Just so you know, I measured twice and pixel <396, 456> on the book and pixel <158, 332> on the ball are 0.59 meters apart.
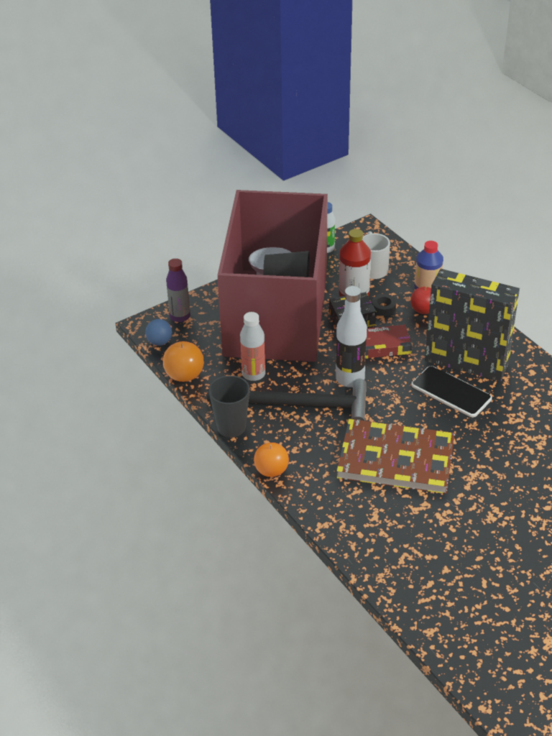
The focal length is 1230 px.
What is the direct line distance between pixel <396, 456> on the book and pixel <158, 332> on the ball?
0.59 meters
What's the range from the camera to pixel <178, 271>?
around 2.62 meters
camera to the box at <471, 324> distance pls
around 2.48 meters
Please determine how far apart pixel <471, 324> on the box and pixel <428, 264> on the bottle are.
around 0.27 meters
